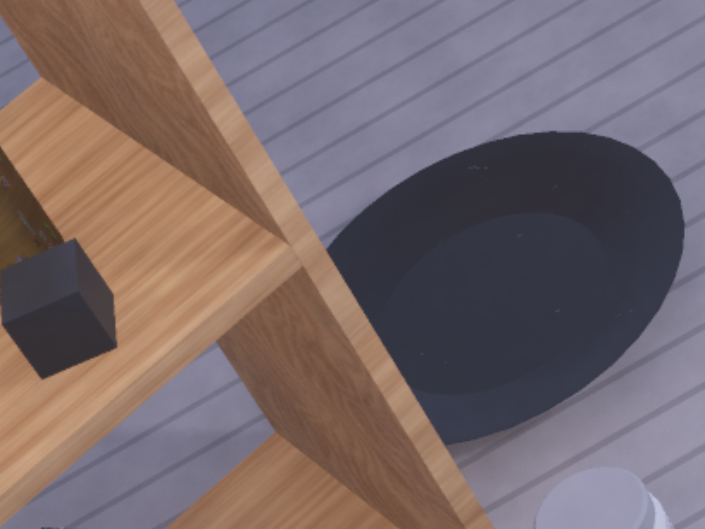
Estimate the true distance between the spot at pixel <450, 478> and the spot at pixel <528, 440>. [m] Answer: 0.2
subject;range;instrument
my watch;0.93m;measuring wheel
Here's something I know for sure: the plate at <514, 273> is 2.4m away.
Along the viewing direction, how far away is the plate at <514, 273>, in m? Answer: 2.4
